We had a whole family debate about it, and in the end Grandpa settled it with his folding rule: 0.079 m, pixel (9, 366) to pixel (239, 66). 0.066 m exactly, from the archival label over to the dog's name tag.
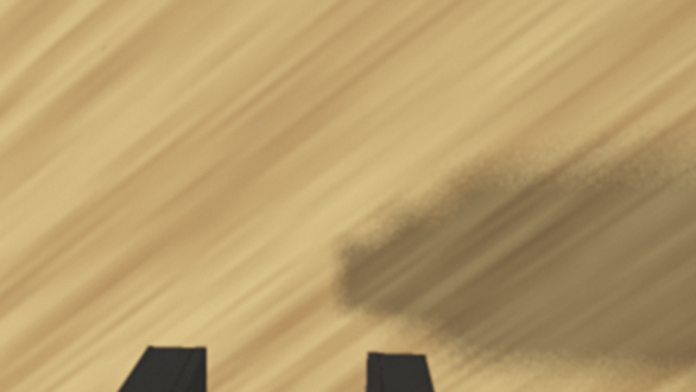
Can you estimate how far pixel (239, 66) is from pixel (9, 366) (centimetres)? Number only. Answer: 7.9
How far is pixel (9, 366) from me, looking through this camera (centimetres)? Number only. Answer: 14.6
